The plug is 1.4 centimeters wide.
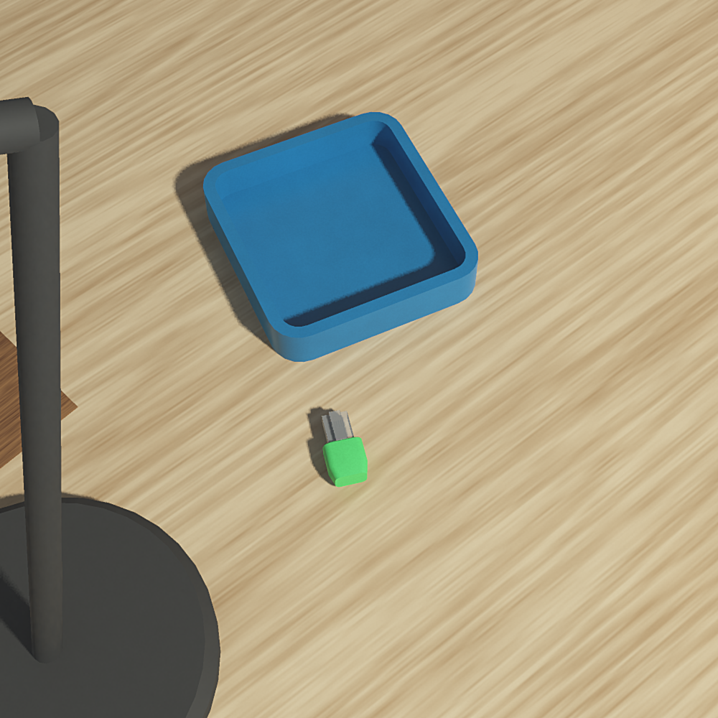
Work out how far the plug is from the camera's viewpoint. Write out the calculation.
Real span = 1.4 cm (your figure)
Endpoints: (323, 452), (362, 442)
Span in pixels = sqrt((362 - 323)^2 + (452 - 442)^2) = 40 px
Focal length: about 1340 px
Depth = focal length * real span / span in pixels = 1340 * 1.4 / 40 = 46.9 cm
